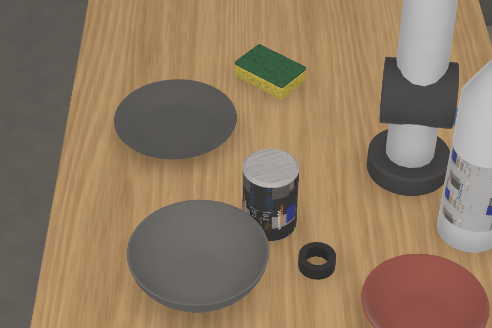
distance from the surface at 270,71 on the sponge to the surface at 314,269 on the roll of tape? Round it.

0.4 meters

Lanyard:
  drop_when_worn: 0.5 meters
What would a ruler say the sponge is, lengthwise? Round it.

0.1 meters

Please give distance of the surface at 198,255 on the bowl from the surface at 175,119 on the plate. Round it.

0.3 meters

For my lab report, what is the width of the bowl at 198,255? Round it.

0.2 meters

